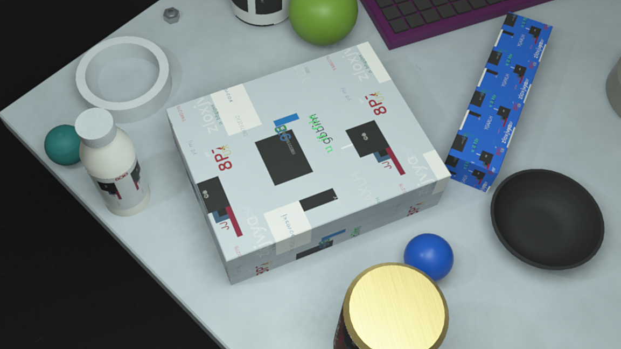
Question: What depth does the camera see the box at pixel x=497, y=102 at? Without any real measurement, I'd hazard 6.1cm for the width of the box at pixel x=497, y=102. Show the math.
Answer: Physical span ~ 4.7 cm
Edge pixels: (474, 91), (521, 110)
Span in pixels = sqrt((521 - 474)**2 + (110 - 91)**2) = 51 px
Focal length ~ 650 px
Depth = focal length * physical span / span in pixels = 650 * 4.7 / 51 = 59.9 cm
